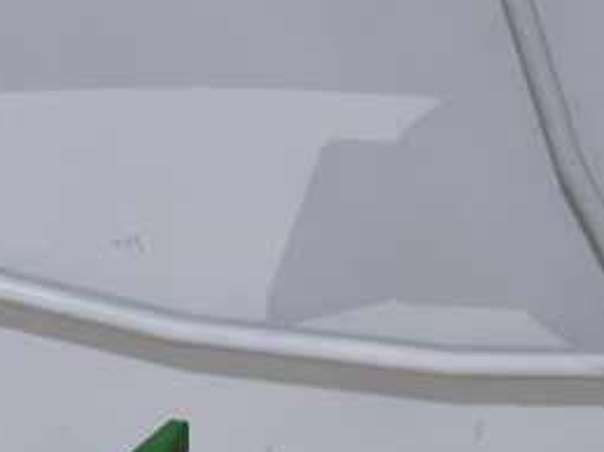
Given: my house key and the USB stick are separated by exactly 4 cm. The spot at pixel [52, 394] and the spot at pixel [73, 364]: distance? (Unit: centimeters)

0.8 centimetres

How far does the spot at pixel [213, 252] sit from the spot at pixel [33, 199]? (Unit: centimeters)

3.7 centimetres

